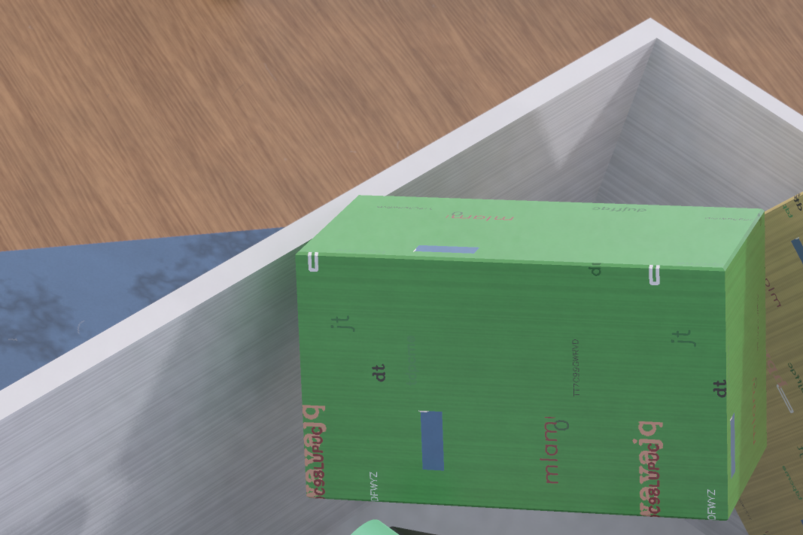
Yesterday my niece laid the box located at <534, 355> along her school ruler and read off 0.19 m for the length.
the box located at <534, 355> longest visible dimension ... 0.19 m
